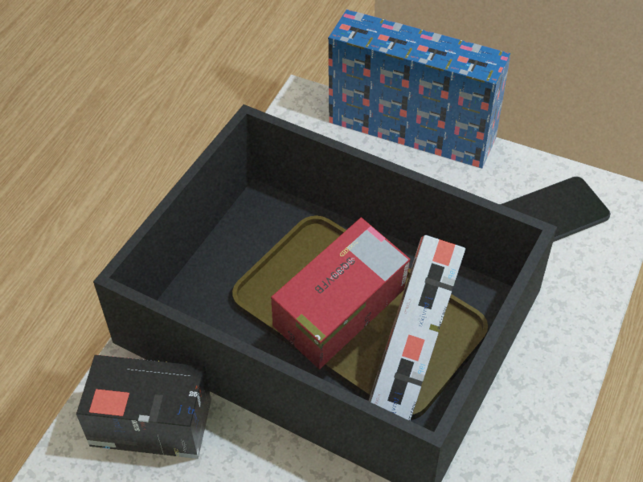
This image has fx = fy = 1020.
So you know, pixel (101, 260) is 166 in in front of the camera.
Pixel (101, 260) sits 166 in from the camera.
